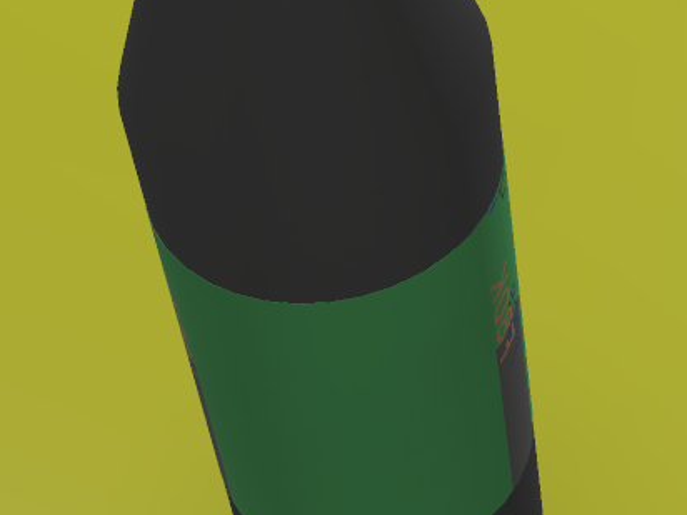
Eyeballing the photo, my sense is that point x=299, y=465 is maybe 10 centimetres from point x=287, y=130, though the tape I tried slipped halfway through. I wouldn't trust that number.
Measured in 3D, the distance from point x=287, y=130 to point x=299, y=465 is 8.1 centimetres.
